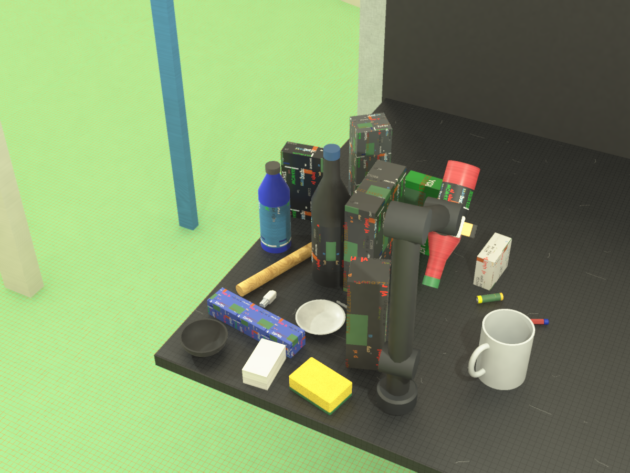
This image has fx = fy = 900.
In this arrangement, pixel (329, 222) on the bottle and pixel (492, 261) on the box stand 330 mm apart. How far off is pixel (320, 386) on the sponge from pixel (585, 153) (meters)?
1.01
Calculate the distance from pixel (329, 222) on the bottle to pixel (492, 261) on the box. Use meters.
0.33
